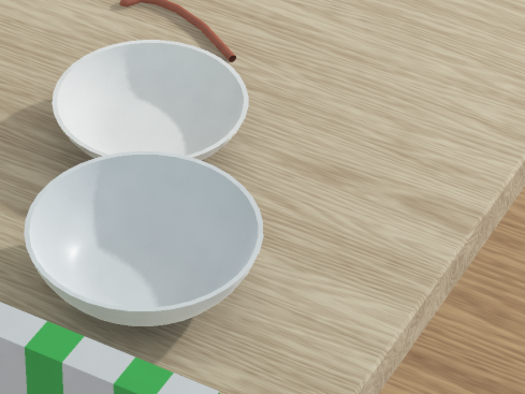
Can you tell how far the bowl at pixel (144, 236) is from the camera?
about 1.45 m

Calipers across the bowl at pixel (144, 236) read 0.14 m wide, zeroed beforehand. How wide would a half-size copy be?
0.07 m

